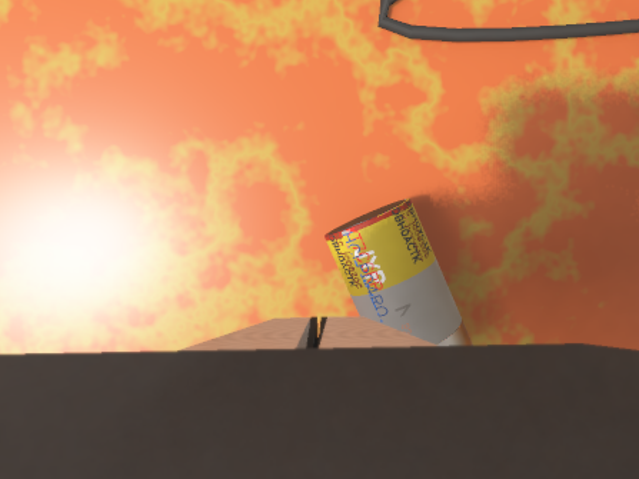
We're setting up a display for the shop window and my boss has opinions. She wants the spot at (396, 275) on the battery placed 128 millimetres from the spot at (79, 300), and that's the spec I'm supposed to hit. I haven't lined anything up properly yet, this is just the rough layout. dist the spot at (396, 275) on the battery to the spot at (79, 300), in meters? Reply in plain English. From the spot at (396, 275) on the battery to the spot at (79, 300) it is 0.12 m.
